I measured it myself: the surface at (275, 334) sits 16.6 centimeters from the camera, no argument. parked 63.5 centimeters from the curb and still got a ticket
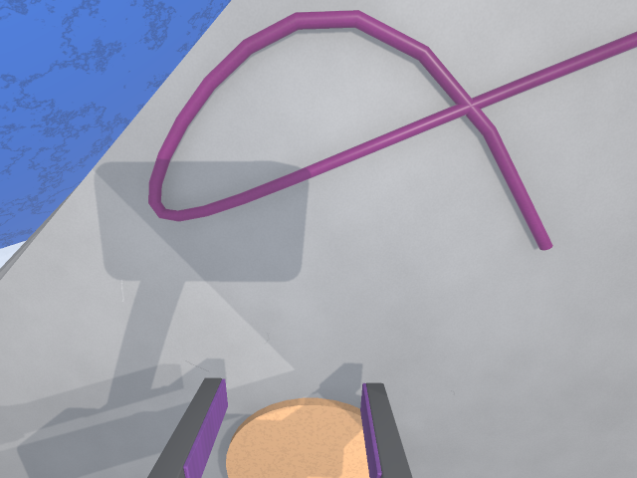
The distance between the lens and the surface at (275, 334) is 16.6 centimeters.
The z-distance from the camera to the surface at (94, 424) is 19.4 centimeters.
